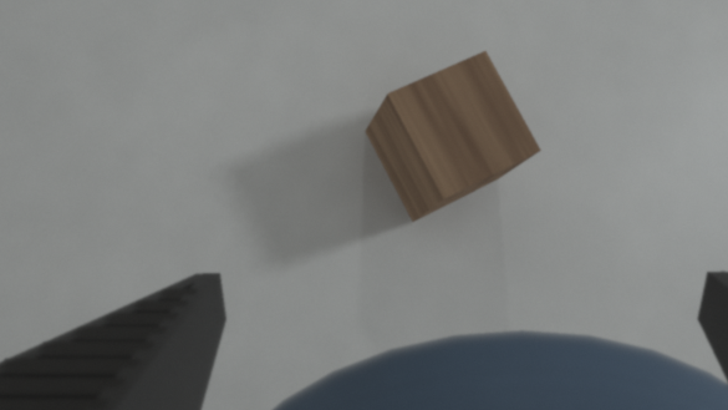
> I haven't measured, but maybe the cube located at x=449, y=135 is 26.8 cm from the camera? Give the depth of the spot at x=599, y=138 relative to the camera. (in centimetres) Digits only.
26
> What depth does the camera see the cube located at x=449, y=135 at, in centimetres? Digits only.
20.9
